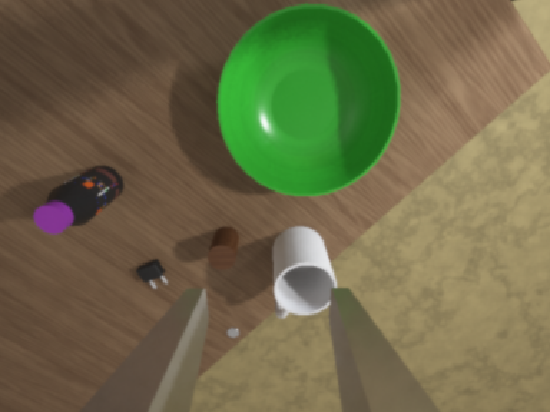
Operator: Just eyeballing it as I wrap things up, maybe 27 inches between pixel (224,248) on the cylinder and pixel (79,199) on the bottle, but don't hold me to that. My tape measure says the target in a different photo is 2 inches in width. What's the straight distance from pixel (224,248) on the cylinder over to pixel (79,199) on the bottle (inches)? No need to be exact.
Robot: 7 inches
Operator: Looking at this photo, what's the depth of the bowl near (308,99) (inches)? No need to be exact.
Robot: 16 inches
